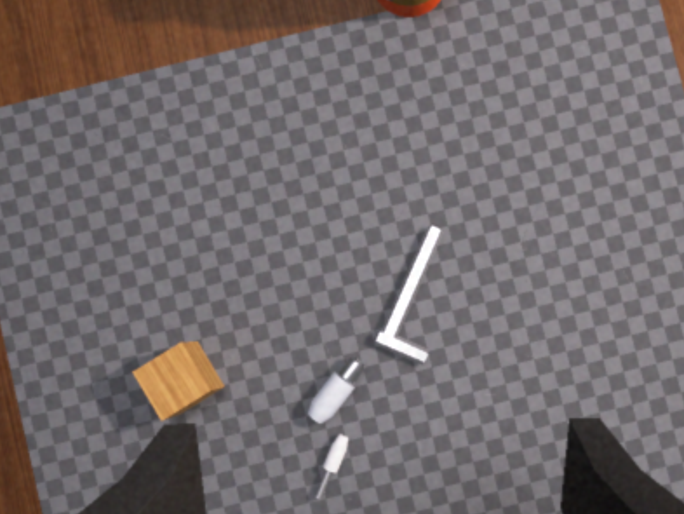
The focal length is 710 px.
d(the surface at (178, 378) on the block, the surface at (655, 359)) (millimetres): 269
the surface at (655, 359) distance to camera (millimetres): 397
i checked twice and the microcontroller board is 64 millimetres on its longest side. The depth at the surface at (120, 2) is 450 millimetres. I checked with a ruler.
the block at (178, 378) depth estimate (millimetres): 390
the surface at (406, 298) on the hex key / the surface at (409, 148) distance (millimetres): 89
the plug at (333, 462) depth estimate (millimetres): 399
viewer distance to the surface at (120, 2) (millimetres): 450
